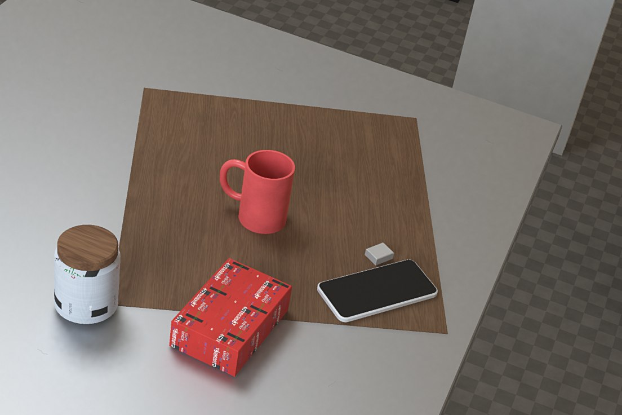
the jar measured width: 0.08 m.
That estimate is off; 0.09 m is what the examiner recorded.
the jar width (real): 0.09 m.
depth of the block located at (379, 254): 1.98 m.
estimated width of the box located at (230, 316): 0.12 m.
